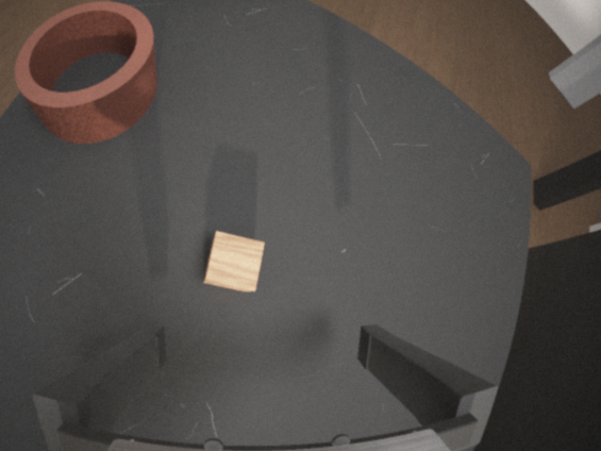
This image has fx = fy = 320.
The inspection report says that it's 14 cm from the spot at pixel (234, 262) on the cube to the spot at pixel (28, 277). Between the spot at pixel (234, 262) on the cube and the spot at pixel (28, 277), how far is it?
14 cm.
